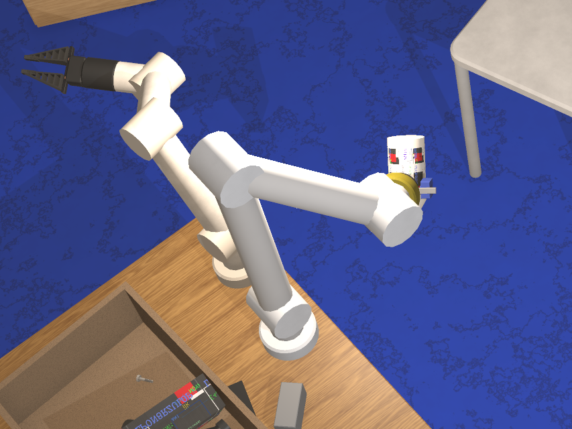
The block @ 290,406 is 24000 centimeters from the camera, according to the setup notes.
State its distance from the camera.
I think there's been a mix-up: it looks like 223 centimeters, not 24000 centimeters.
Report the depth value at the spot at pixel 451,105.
342 centimeters.
